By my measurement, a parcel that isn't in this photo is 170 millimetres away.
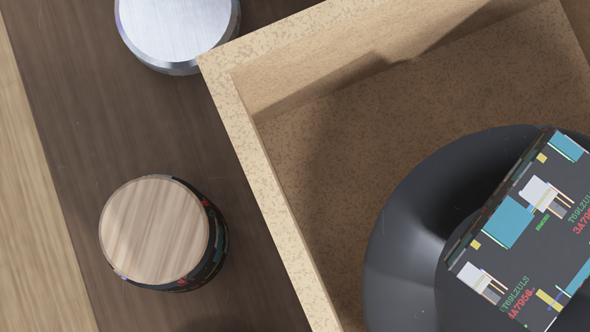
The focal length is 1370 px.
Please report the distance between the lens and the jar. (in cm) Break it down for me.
True size ≈ 7.2 cm
Endpoints: (153, 289), (175, 176)
Apparent size = √((175 - 153)² + (289 - 176)²) = 115 px
Depth = focal length · true size / apparent size = 1370 · 7.2 / 115 = 85.8 cm
